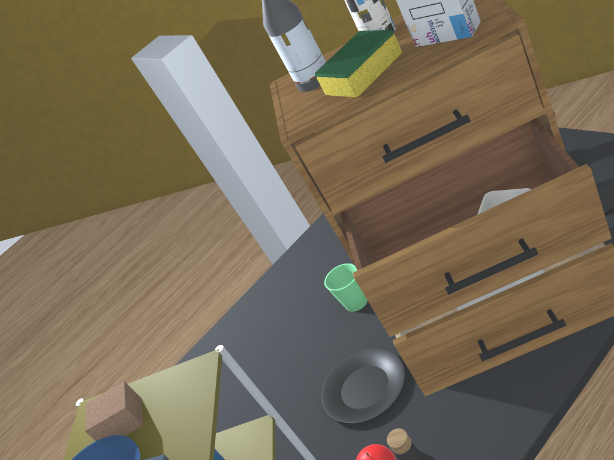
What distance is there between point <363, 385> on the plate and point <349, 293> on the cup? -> The distance is about 21.2 centimetres.
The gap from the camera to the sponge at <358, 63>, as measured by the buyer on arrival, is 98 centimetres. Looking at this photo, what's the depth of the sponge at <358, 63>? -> Depth: 98 centimetres.
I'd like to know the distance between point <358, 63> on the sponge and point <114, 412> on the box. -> 60.1 centimetres
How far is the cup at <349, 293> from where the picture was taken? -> It's 150.5 centimetres away.
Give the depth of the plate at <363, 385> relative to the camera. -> 137.8 centimetres from the camera.
